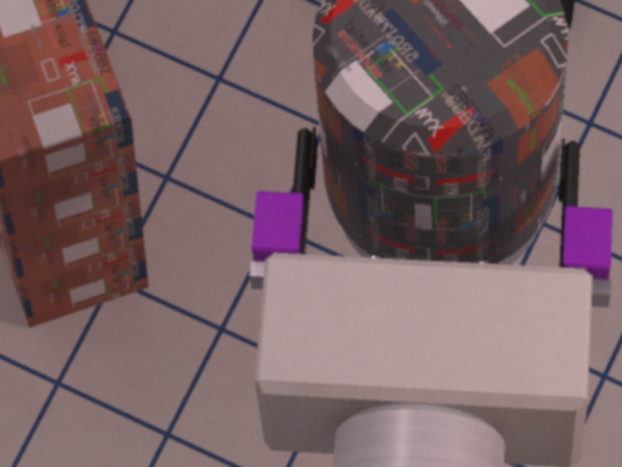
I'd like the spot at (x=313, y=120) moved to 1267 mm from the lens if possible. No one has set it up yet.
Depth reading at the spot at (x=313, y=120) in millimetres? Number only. 1374
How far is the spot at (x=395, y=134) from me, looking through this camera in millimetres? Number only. 904
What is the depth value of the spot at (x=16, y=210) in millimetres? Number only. 1198
